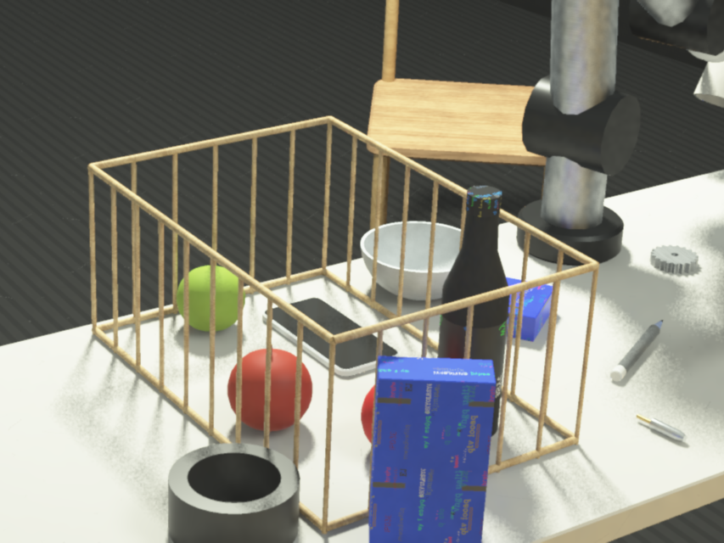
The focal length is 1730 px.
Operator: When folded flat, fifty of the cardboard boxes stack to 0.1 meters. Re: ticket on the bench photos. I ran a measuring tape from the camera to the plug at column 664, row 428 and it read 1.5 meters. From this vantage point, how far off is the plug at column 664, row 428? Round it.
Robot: 1.5 meters
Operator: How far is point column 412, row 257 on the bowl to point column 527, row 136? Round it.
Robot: 0.2 meters
